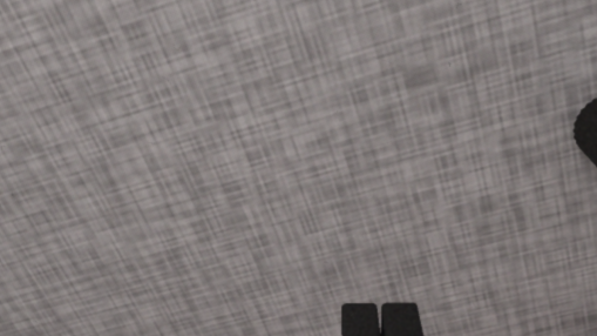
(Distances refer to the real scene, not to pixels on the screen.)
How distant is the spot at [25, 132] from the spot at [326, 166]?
14.8 cm.
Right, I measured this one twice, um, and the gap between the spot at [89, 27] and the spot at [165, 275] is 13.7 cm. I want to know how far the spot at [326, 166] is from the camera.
30.1 cm.
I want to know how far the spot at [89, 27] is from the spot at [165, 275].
13.7 cm.
